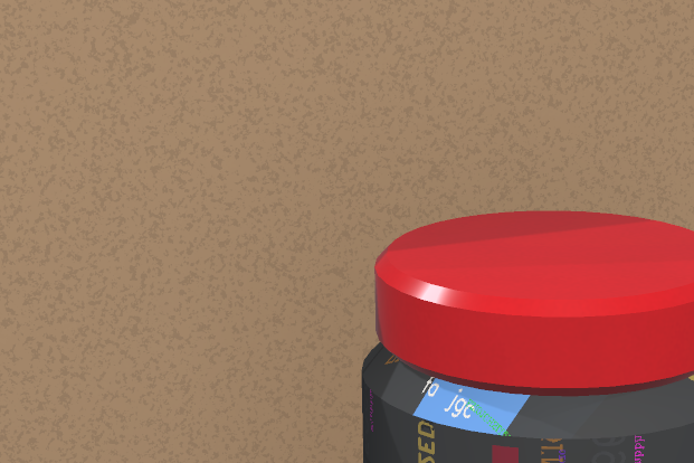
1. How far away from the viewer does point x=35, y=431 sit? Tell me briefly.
The camera sees point x=35, y=431 at a depth of 289 millimeters.
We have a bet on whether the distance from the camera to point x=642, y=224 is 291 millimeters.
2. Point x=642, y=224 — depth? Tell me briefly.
In camera coordinates, point x=642, y=224 has a depth of 277 millimeters.
